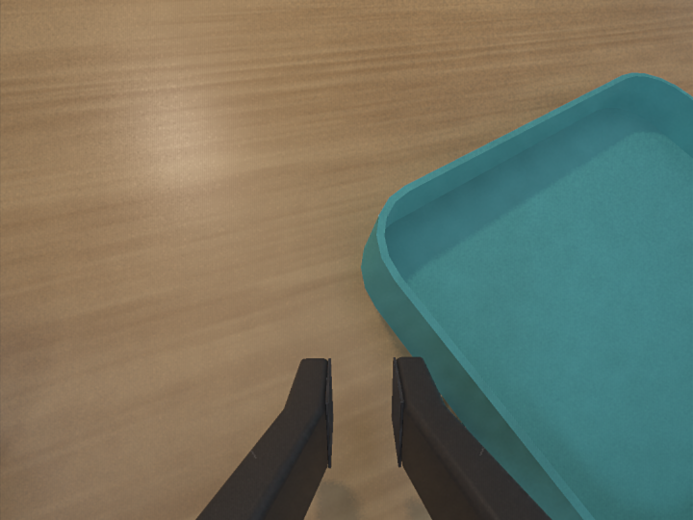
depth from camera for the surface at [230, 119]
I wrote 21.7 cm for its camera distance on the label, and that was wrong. 17.7 cm
